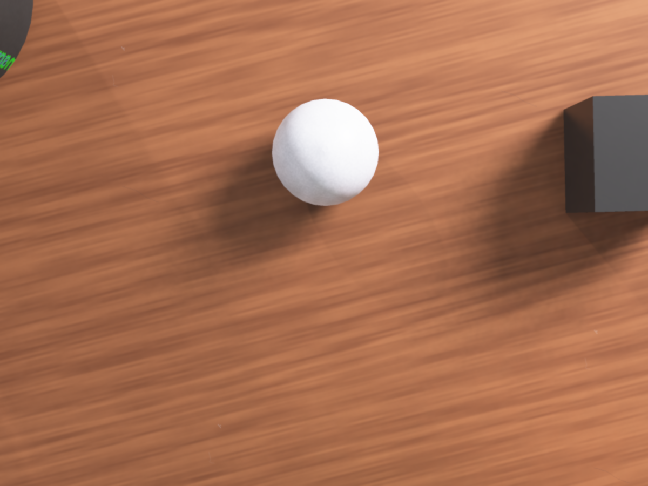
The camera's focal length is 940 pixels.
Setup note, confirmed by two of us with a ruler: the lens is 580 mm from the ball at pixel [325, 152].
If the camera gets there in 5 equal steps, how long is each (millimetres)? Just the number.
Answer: 116
